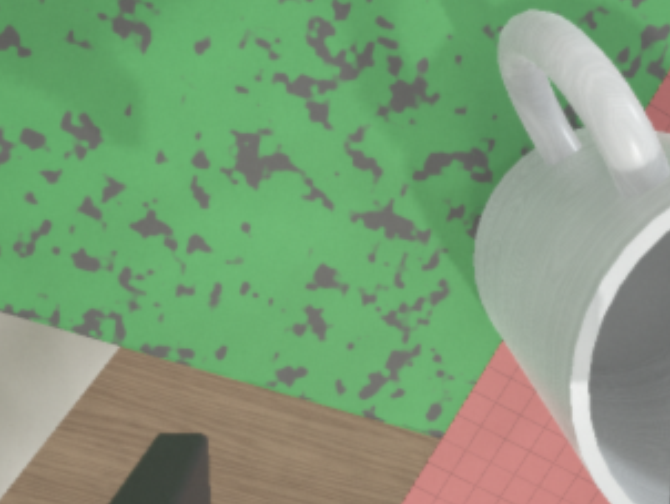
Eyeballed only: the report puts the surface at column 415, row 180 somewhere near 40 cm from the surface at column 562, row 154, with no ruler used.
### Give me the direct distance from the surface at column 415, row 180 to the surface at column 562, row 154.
4.3 cm

